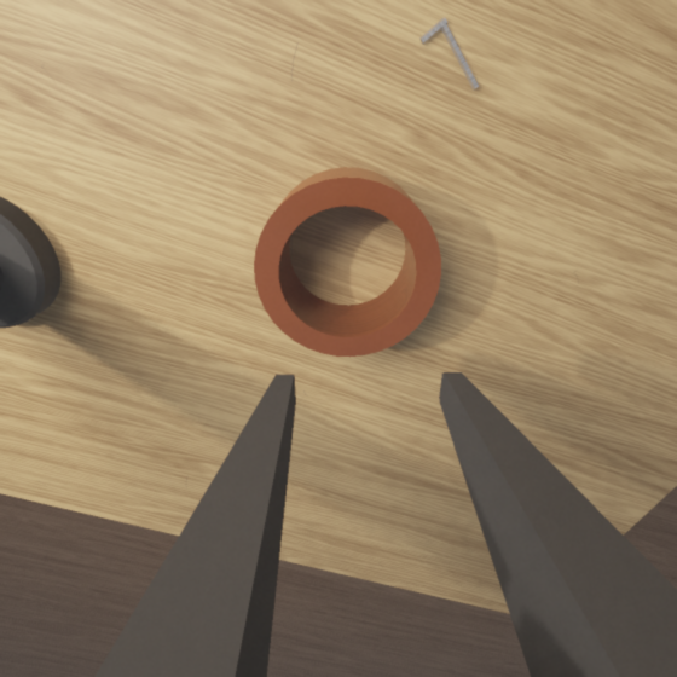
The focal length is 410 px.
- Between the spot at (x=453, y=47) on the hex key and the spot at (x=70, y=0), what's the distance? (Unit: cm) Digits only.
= 19.8
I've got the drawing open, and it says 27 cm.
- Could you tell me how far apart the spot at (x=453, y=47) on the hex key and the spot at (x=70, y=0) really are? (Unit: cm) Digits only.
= 27
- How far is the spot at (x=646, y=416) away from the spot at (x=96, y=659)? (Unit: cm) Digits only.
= 321.8
